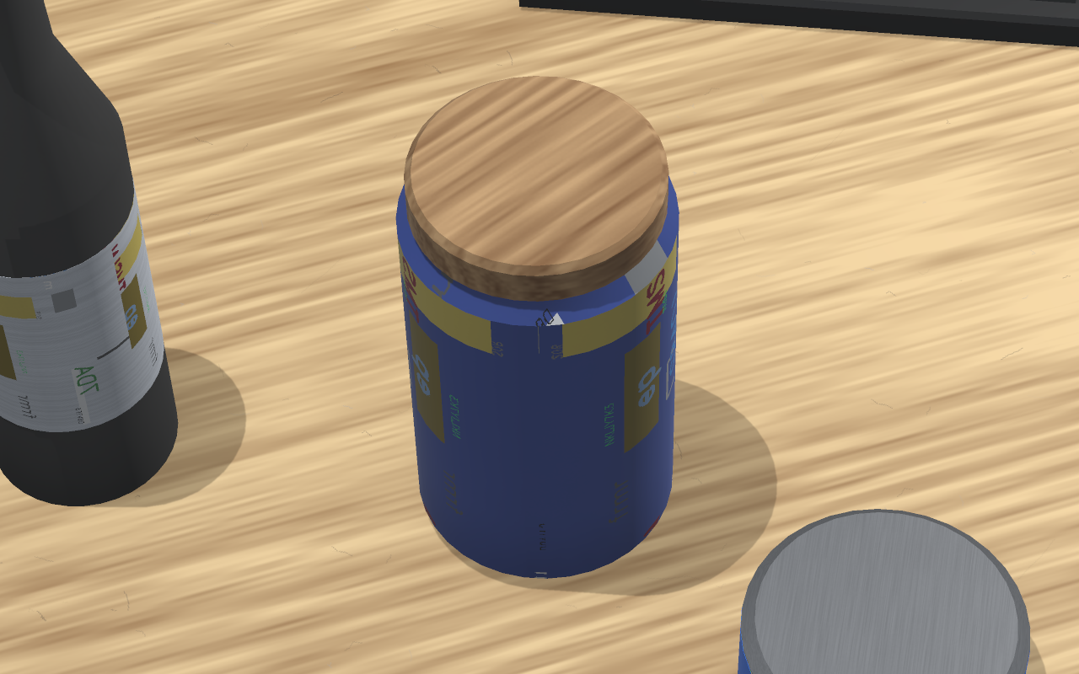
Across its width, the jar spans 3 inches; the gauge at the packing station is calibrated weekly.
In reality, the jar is 3 inches wide.
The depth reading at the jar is 33 inches.
